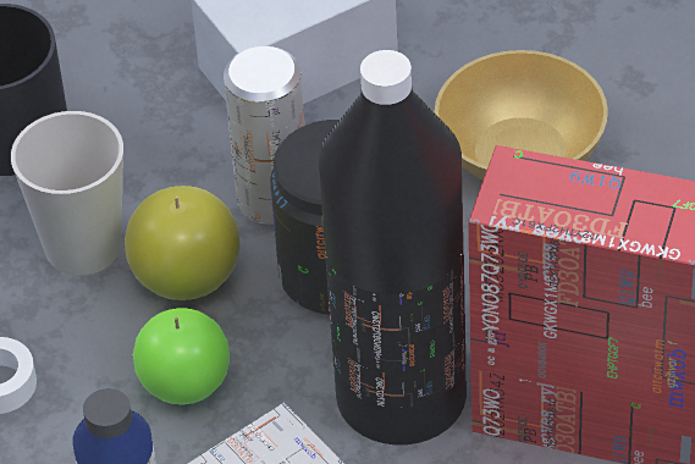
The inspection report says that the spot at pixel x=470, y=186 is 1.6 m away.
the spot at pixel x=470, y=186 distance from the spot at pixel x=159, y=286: 0.2 m
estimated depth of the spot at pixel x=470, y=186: 1.6 m
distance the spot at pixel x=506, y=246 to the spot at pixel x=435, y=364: 0.1 m
